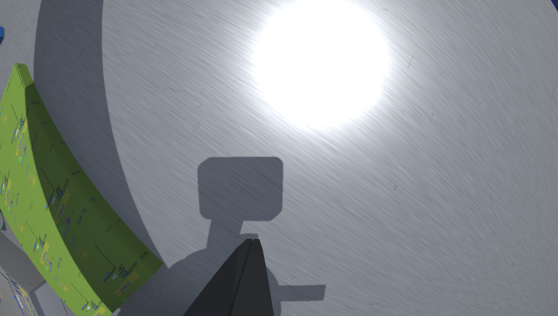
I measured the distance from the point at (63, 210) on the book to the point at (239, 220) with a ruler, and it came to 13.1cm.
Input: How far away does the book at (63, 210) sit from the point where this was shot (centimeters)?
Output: 12.1 cm
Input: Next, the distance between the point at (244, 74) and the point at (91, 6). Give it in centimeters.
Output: 13.1 cm
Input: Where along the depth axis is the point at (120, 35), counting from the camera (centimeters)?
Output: 11.5 cm
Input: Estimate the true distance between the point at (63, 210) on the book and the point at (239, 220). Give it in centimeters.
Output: 13.1 cm
